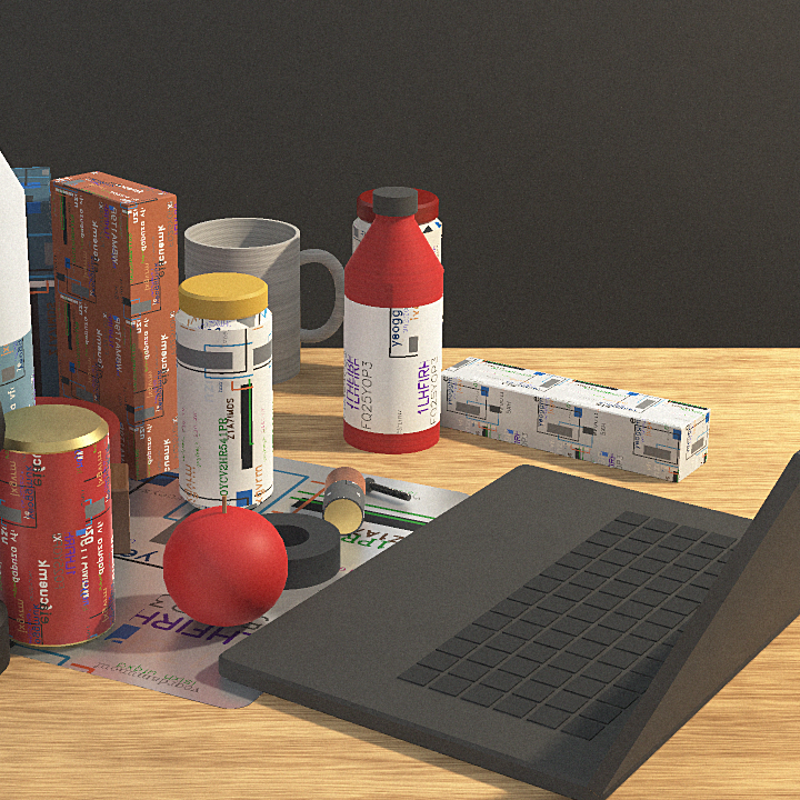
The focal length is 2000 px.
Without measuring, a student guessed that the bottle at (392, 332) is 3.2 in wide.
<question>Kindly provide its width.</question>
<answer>2.6 in</answer>
